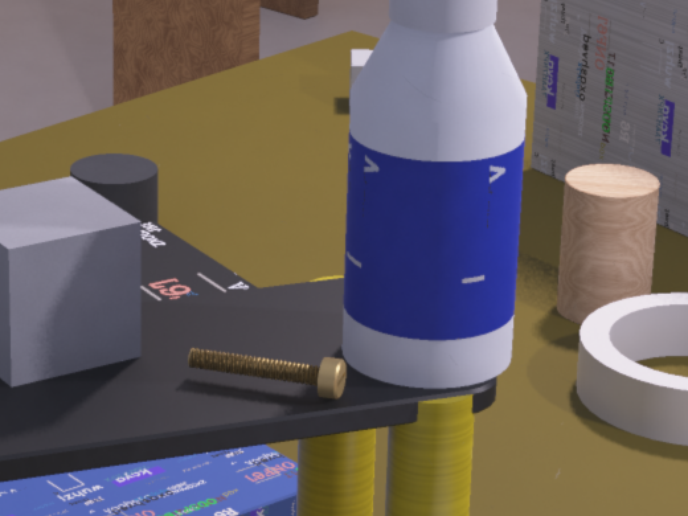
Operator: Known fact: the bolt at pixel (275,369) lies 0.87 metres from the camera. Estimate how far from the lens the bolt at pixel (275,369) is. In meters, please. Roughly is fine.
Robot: 0.87
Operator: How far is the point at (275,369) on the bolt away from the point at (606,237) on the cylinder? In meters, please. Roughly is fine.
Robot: 0.49
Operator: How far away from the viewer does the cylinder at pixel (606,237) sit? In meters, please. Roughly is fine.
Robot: 1.33
